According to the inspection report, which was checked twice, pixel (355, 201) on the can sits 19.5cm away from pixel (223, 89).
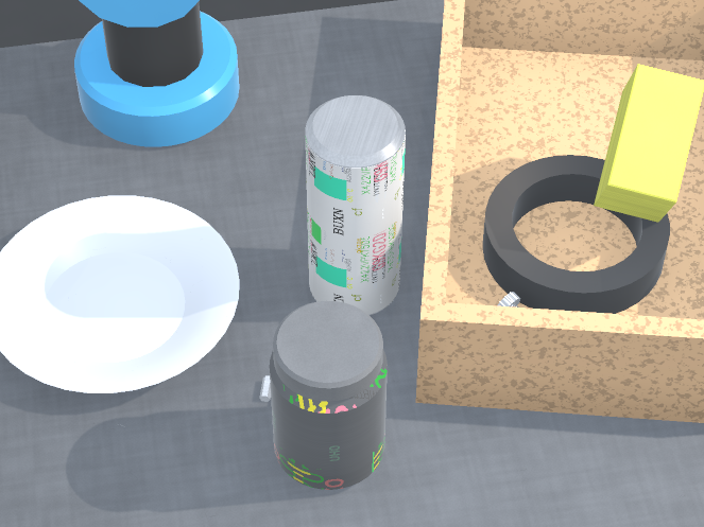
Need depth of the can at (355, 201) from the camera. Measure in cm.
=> 92 cm
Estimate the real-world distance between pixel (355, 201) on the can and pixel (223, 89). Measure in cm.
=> 19.5 cm
